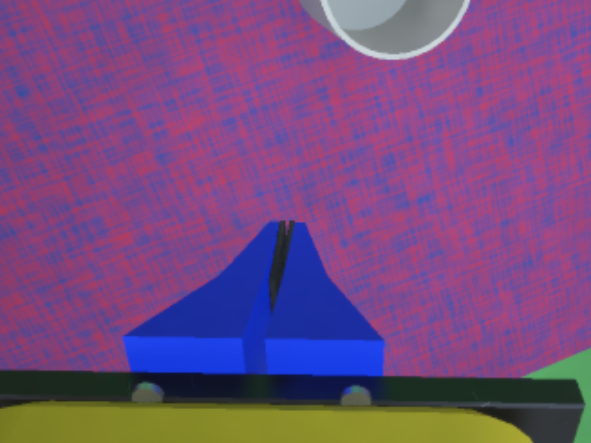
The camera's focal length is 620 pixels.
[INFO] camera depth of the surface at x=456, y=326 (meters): 0.53
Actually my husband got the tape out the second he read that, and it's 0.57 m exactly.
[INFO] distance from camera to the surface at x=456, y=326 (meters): 0.57
